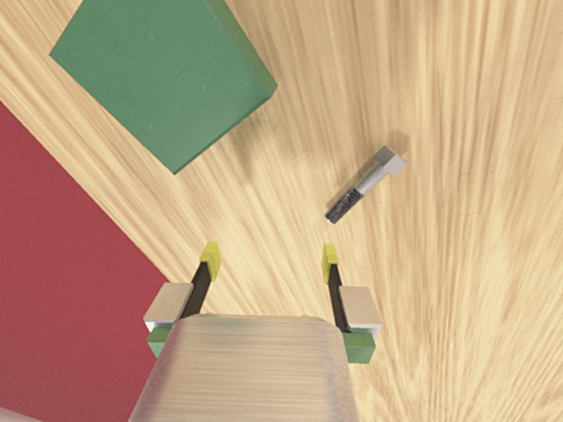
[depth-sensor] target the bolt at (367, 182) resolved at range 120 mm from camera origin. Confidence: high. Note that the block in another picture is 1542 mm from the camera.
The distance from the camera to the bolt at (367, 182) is 120 mm.
